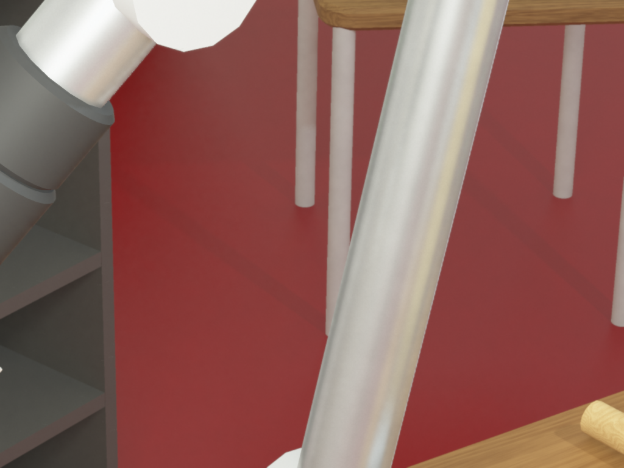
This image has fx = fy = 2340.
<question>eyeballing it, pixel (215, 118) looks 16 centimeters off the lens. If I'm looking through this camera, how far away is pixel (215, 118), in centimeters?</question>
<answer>364</answer>
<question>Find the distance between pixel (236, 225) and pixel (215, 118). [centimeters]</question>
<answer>37</answer>
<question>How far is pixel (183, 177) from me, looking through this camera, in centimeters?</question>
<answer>345</answer>
